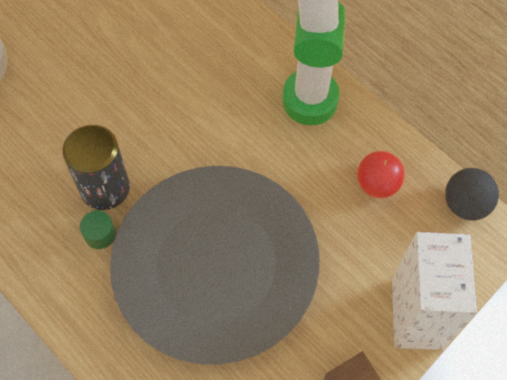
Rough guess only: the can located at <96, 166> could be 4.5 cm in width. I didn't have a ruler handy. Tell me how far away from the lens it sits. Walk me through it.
Actual span ≈ 6.3 cm
Opposite edges: (72, 177), (121, 157)
Span in the image = √((121 - 72)² + (177 - 157)²) = 53 px
Focal length ≈ 770 px
Distance = focal length × actual span / span in the image = 770 × 6.3 / 53 = 91.5 cm
